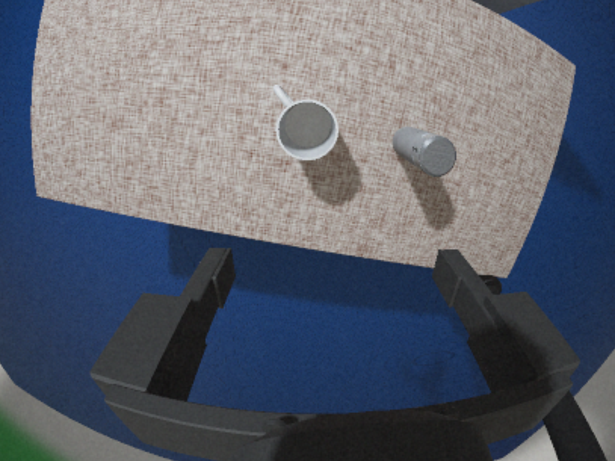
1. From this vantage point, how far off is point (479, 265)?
547 millimetres
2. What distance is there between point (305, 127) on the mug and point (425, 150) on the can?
196 millimetres
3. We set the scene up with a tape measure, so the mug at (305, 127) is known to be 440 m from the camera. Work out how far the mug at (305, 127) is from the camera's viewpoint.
I think there's been a mix-up: it looks like 436 millimetres, not 440 m.
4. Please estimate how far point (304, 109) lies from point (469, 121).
286 millimetres
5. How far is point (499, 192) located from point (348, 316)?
1230 millimetres
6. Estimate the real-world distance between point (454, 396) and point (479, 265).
2202 millimetres
